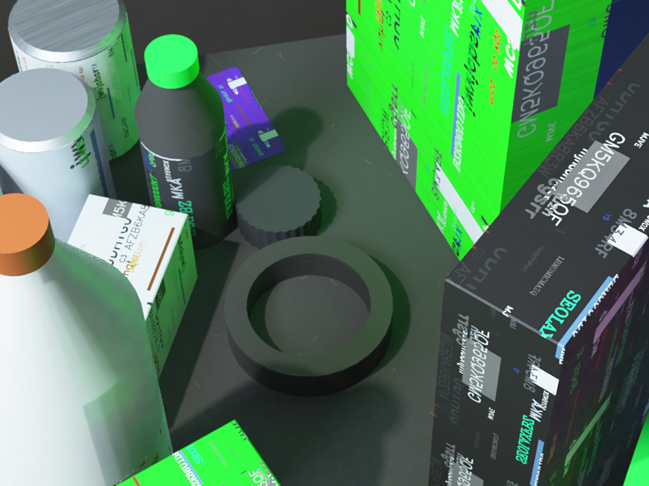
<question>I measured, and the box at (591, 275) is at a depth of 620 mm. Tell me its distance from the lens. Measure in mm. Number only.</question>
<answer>620</answer>
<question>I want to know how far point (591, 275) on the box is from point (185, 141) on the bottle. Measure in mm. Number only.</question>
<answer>342</answer>
